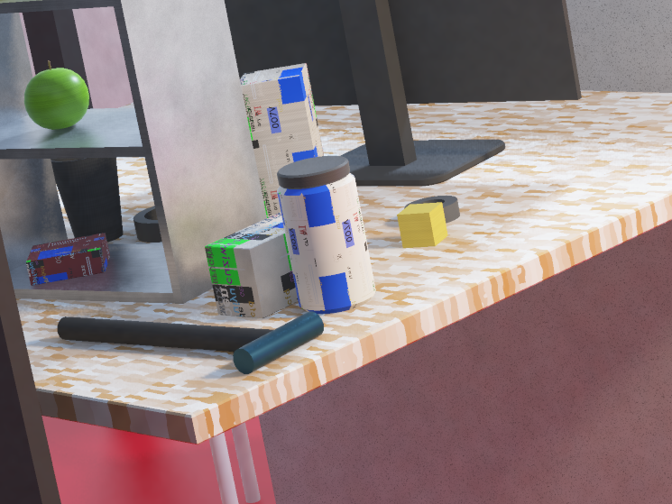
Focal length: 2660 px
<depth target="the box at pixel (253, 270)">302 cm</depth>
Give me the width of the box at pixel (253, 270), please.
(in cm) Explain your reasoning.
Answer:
Depth: about 302.0 cm (from the question)
Endpoints: (211, 277), (289, 261)
Apparent size = sqrt((289 - 211)^2 + (277 - 261)^2) = 80 px
Actual size = depth * apparent size / focal length = 302.0 * 80 / 2660 = 9.1 cm
